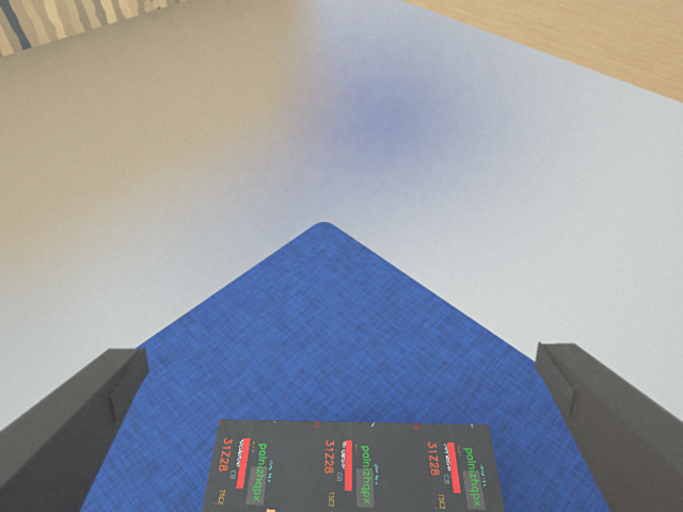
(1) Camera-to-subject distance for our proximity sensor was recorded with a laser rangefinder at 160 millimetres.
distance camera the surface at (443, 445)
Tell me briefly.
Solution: The surface at (443, 445) has a depth from the camera of 301 millimetres.
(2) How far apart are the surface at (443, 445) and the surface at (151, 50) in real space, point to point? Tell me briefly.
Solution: Measured point to point, the surface at (443, 445) and the surface at (151, 50) are 804 millimetres apart.
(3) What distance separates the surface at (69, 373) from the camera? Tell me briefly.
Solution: The surface at (69, 373) sits 416 millimetres from the camera.
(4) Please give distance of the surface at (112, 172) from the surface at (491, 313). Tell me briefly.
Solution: The surface at (112, 172) and the surface at (491, 313) are 476 millimetres apart.
